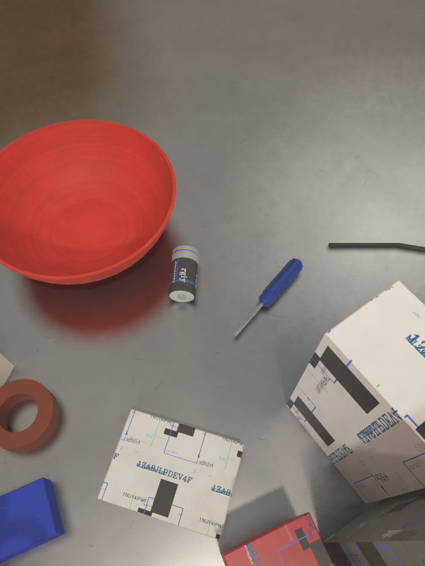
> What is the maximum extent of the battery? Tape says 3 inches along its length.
3 inches
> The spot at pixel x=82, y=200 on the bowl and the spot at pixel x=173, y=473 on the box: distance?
Approximately 16.3 inches
